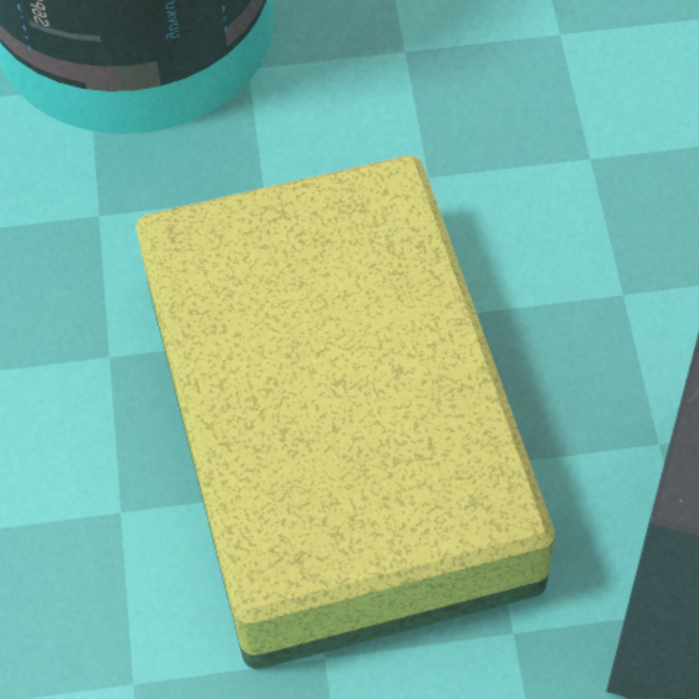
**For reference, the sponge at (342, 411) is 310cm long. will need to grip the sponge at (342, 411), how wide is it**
6cm

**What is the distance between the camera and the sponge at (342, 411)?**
35.8cm

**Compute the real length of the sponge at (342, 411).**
That 310cm doesn't fit this picture. I'd estimate 9.4cm.

